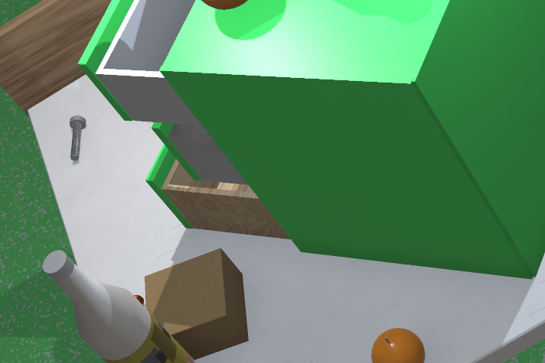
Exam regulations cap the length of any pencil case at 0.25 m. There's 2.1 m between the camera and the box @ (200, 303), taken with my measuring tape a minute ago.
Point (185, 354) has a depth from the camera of 2.1 m.
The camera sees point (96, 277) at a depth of 2.3 m.
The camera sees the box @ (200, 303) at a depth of 2.1 m.
